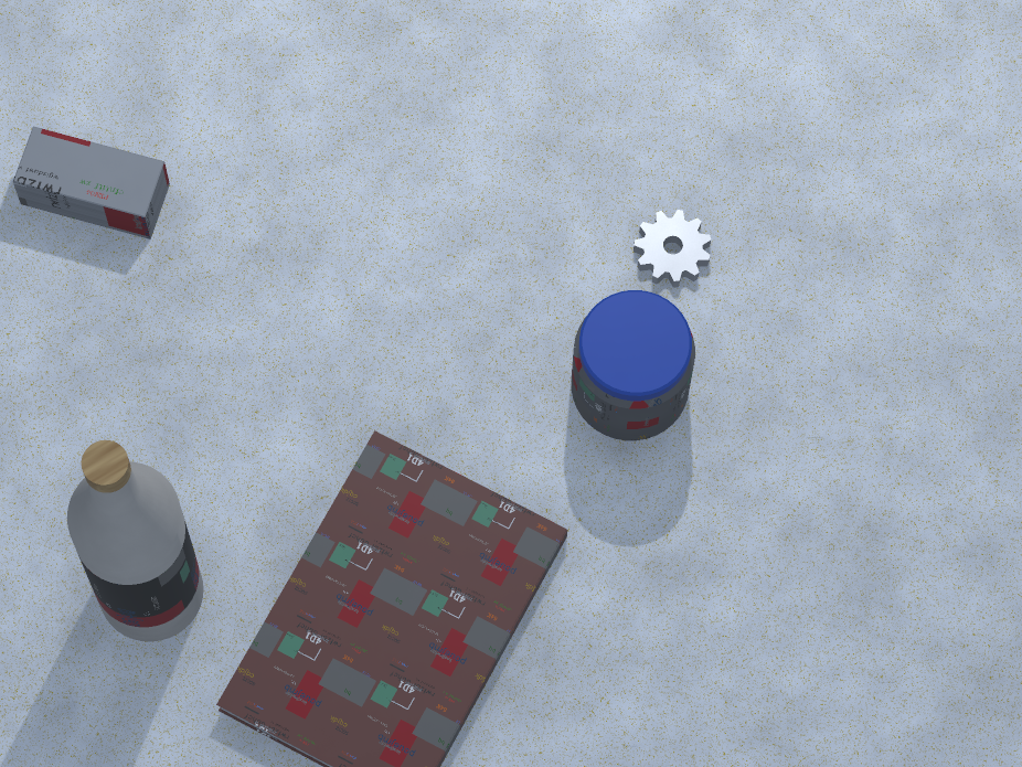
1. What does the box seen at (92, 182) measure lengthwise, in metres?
0.11
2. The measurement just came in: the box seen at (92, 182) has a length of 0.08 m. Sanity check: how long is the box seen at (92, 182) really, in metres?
0.08
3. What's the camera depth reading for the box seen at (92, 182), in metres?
1.74
